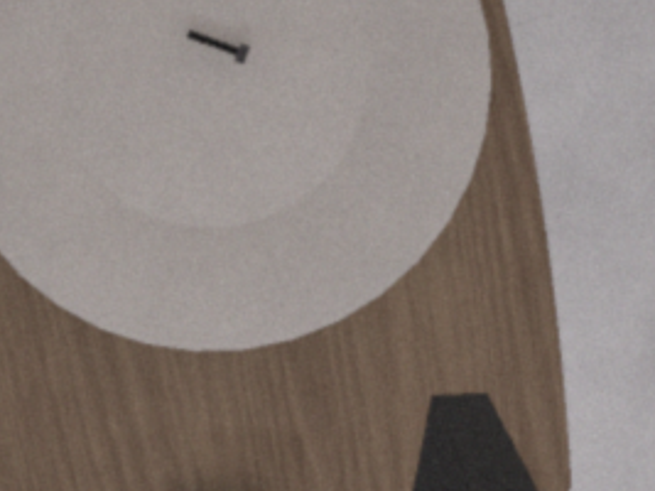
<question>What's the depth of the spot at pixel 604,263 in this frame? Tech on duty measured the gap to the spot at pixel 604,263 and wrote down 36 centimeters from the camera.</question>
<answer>36 centimeters.</answer>
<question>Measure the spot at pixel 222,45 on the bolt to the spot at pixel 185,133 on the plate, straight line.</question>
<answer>4.2 centimeters.</answer>
